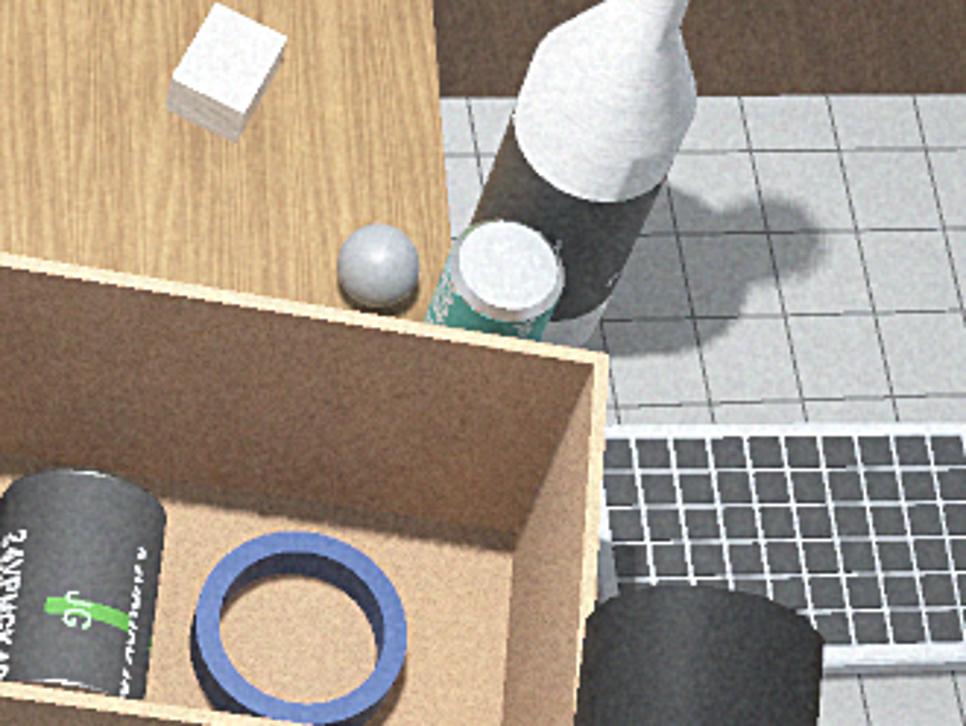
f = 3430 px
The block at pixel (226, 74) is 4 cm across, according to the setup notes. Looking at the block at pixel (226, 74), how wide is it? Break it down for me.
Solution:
Actual span = 4.0 cm (from the question)
No estimate is needed, so the answer is 4.0 cm.
